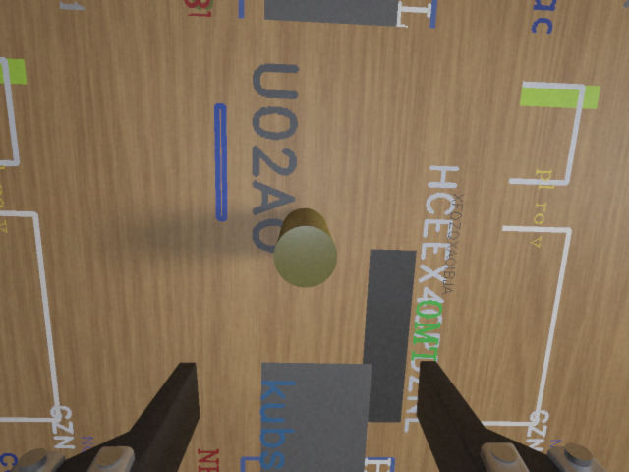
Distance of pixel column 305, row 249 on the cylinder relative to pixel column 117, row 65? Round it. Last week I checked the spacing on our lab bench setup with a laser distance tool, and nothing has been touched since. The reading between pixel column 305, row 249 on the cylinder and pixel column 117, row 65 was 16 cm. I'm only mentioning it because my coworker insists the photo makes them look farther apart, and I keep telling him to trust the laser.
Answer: No need to estimate: it's 16 cm.
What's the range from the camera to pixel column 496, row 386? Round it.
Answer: Depth: 27 cm.
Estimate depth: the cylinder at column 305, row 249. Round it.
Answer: 17 cm.
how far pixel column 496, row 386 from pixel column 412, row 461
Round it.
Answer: Straight line: 8 cm.
